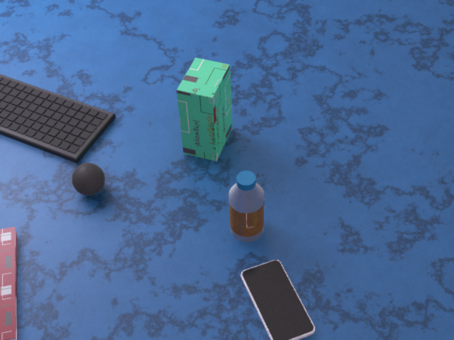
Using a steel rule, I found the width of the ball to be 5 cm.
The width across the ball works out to 5 cm.
